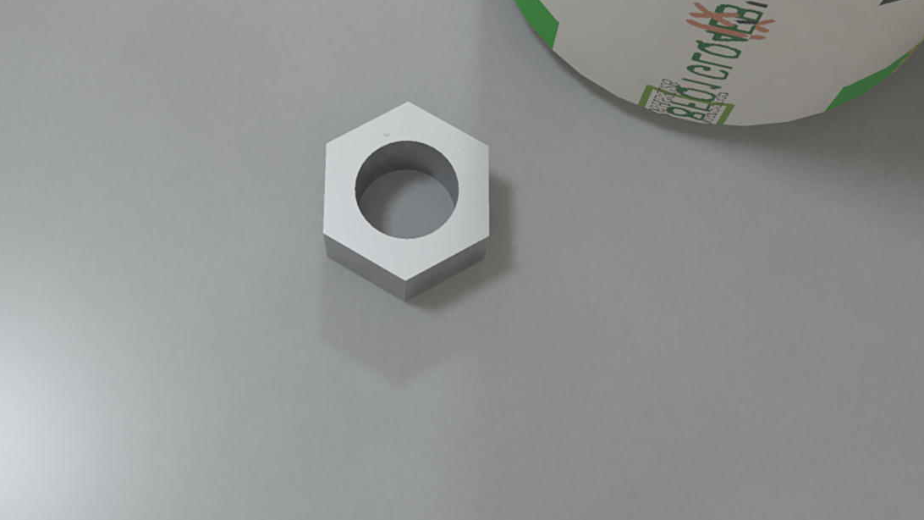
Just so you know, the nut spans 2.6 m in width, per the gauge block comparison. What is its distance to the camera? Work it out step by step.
2.6 m can't be right, so I'll go by the picture.
True size ≈ 2.6 cm
Opposite edges: (324, 201), (488, 201)
Apparent size = 488 − 324 = 164 px
Focal length ≈ 1370 px
Distance = focal length × true size ÷ apparent size = 1370 × 2.6 ÷ 164 = 21.7 cm
